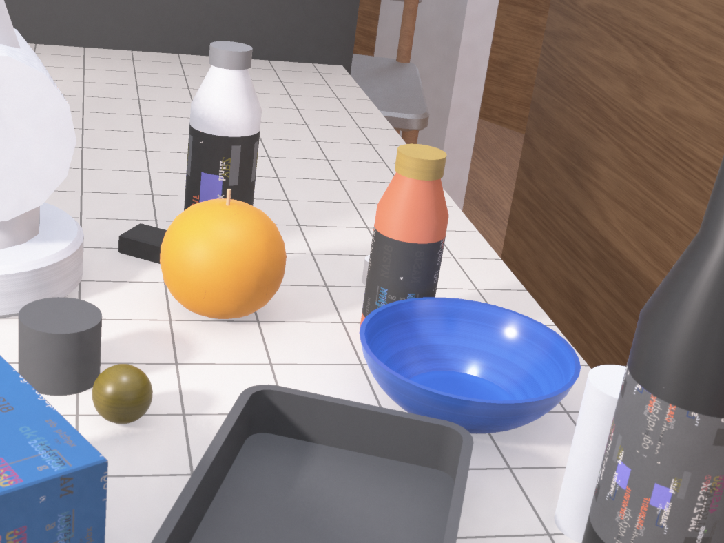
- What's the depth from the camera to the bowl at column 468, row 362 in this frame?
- Roughly 67.1 cm from the viewpoint.
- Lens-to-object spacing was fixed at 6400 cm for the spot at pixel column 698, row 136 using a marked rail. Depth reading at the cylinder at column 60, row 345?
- Roughly 58 cm from the viewpoint.
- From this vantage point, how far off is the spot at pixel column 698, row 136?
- 6400 cm can't be right. It looks like about 109.1 cm.
